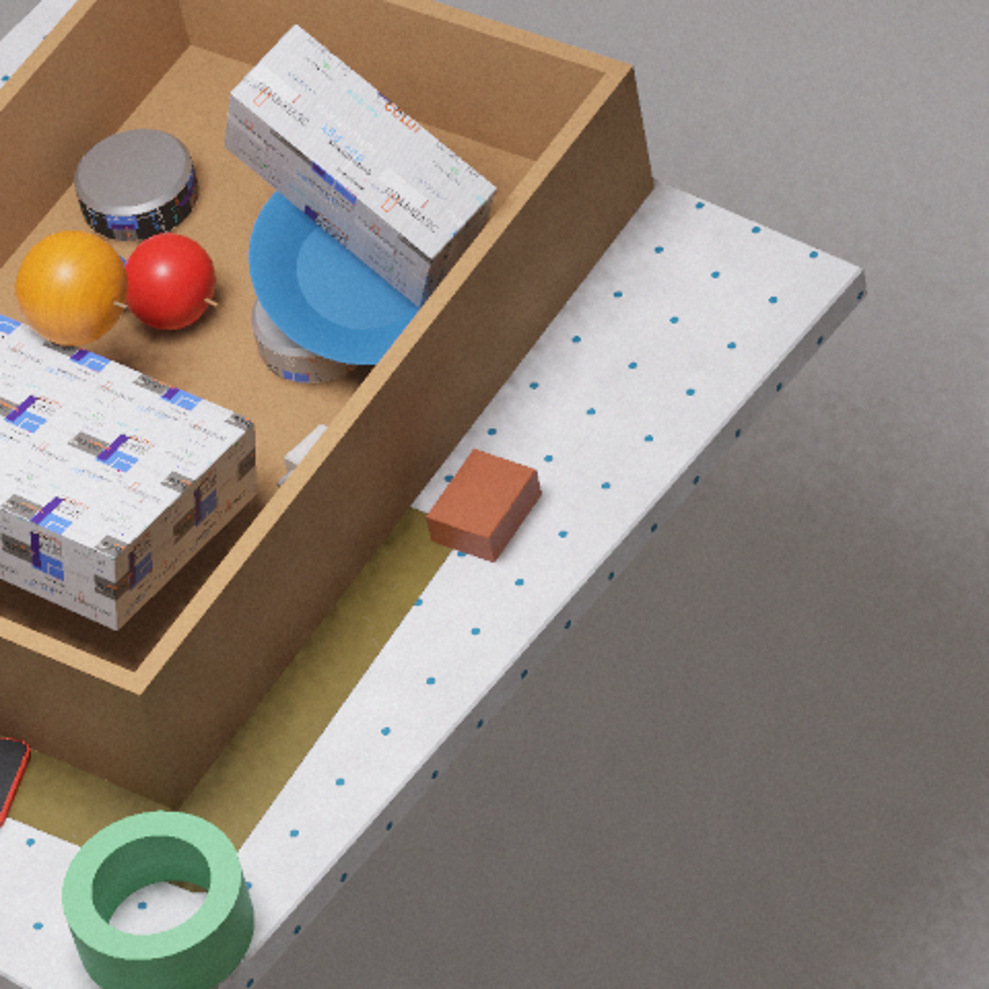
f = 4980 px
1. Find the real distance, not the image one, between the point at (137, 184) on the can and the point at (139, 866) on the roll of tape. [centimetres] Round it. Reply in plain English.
I'd say 59 centimeters.
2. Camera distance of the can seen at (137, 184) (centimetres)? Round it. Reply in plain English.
That's 351 centimeters.
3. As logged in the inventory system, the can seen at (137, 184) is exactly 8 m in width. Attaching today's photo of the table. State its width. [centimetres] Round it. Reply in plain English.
That 8 m doesn't fit this picture. I'd estimate 8 centimeters.
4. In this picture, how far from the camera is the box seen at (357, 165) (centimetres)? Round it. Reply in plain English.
About 329 centimeters.
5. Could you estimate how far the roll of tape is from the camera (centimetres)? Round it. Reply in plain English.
I'd estimate 313 centimeters.
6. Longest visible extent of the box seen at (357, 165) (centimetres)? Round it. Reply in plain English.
It comes to about 19 centimeters.
